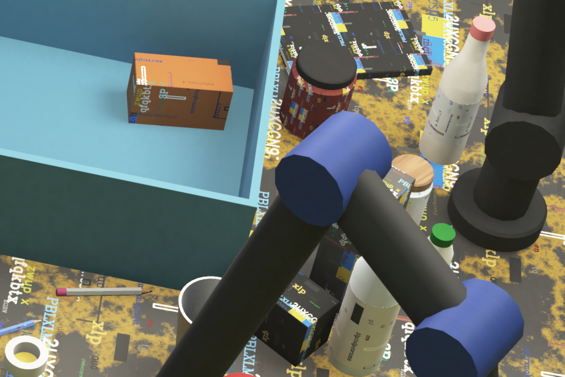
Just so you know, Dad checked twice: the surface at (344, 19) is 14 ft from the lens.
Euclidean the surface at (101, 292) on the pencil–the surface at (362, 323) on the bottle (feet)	1.4
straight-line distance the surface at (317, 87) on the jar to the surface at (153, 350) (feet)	2
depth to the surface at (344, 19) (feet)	14
